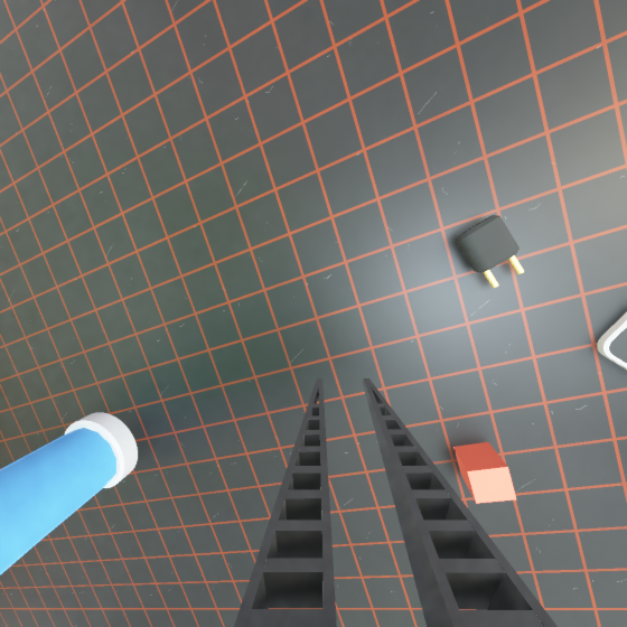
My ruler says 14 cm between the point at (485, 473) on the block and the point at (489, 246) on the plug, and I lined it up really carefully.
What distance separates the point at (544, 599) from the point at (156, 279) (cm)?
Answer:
39.2 cm
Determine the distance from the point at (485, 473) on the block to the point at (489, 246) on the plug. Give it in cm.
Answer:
14 cm
